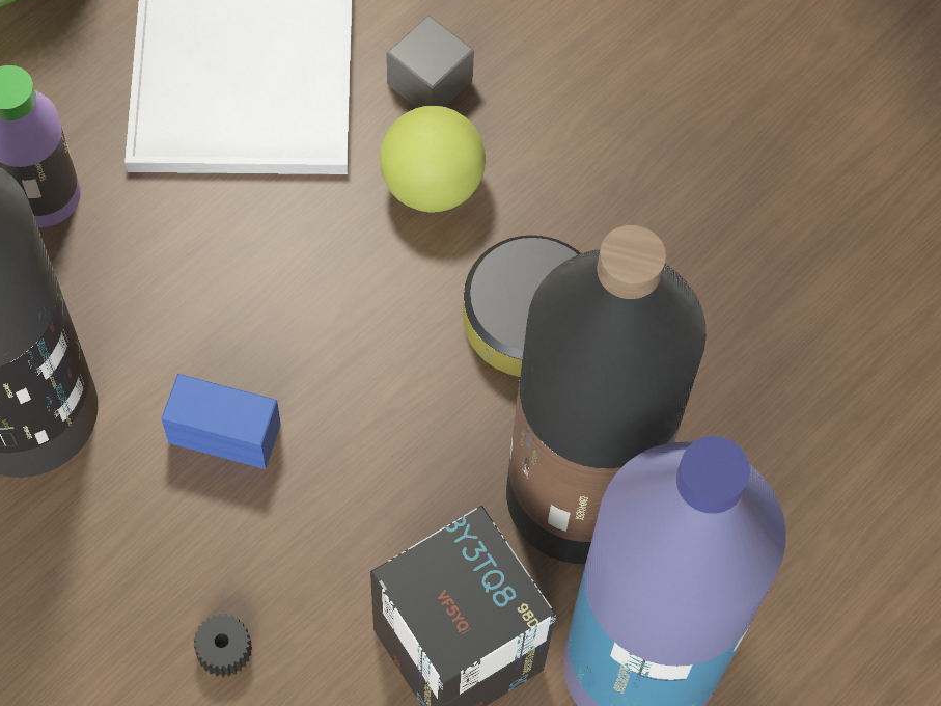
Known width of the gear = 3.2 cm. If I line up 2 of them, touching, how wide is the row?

That comes to 6.4 cm.

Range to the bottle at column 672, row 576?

Depth: 90.4 cm.

